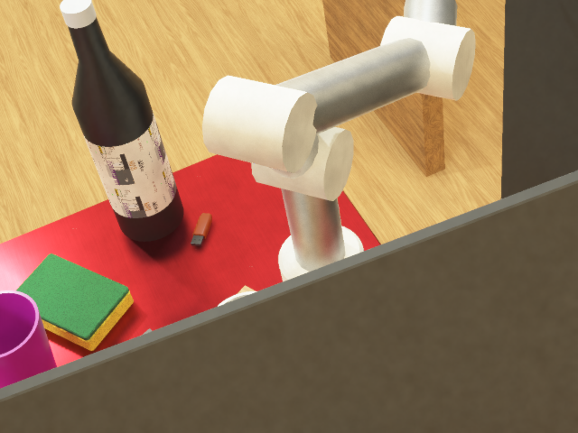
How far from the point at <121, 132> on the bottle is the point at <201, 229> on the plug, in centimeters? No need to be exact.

roughly 16 cm

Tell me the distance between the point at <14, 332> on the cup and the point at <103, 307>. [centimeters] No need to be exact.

roughly 9 cm

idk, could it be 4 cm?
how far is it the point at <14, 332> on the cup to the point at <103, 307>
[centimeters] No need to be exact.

roughly 9 cm

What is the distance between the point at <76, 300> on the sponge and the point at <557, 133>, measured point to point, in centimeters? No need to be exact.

roughly 63 cm

